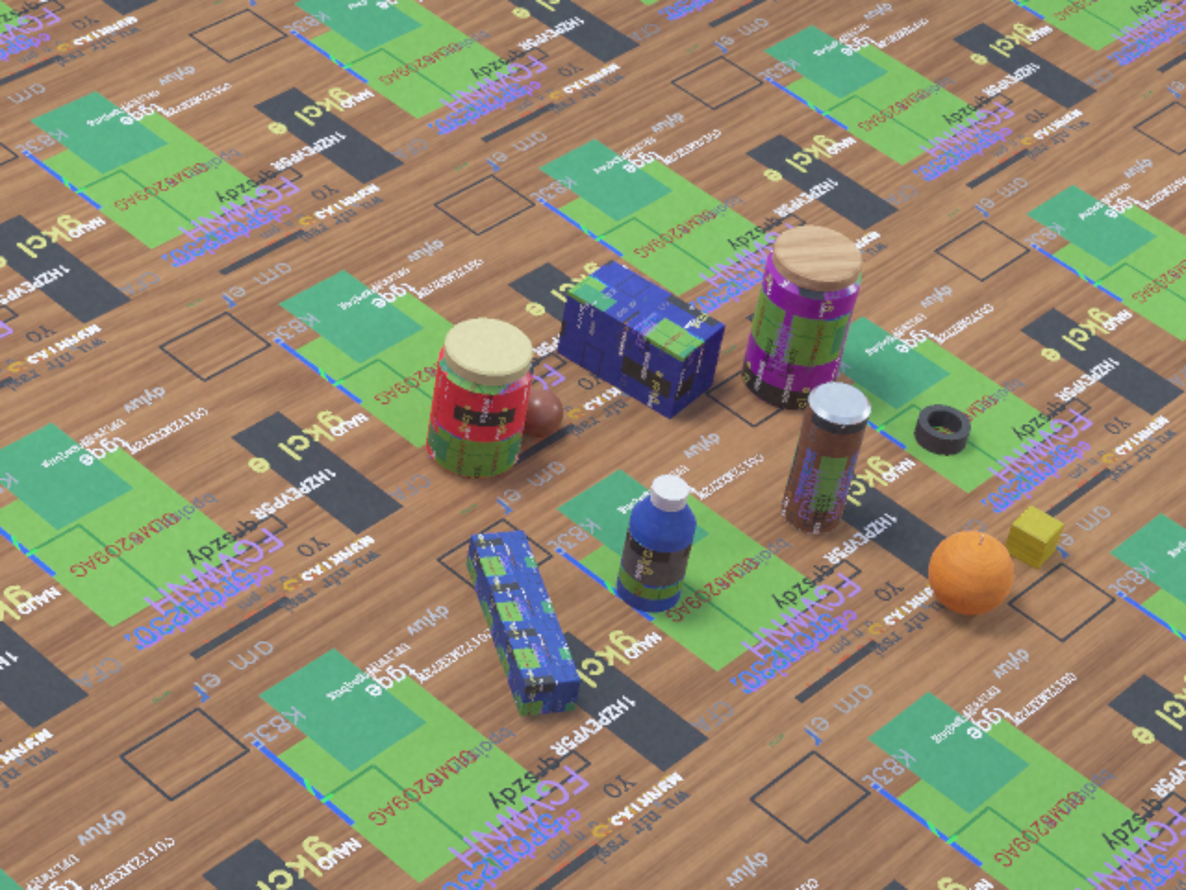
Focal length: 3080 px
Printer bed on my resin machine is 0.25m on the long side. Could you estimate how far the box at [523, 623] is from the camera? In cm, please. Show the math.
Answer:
True size ~ 5.2 cm
Opposite edges: (492, 633), (553, 611)
Size in the image = sqrt((553 - 492)**2 + (633 - 611)**2) = 65 px
Distance = focal length * true size / size in the image = 3080 * 5.2 / 65 = 246.4 cm
